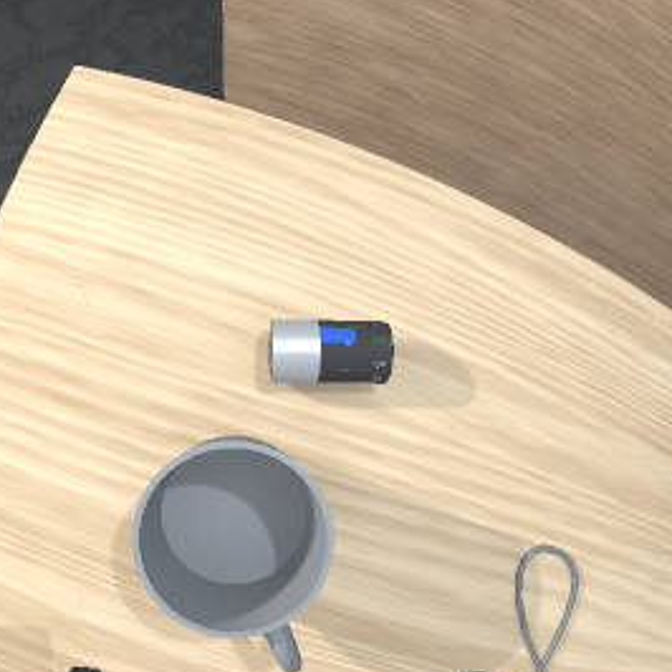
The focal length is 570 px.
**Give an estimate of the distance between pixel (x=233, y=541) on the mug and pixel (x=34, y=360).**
roughly 0.151 m

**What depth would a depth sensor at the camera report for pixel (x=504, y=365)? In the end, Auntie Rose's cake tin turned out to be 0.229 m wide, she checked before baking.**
roughly 0.334 m

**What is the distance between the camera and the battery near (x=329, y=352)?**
roughly 0.282 m

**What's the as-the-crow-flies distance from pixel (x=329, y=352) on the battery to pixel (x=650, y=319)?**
roughly 0.237 m

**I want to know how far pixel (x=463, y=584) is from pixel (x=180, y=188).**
roughly 0.285 m

